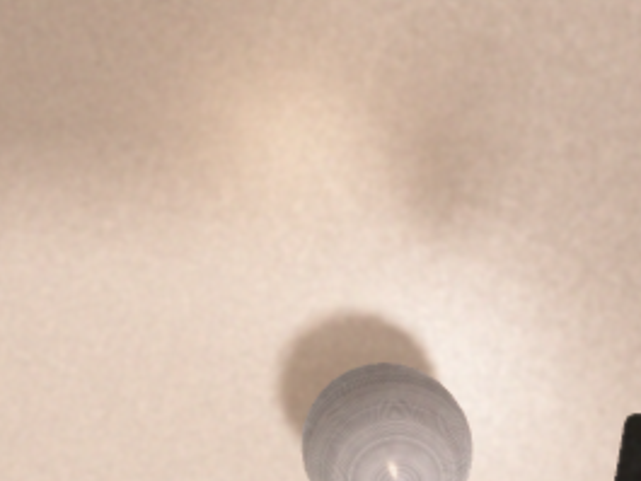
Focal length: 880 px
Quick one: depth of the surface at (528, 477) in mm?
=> 233 mm
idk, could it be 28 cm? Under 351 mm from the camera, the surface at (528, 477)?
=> yes
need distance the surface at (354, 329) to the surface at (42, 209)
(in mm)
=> 84 mm
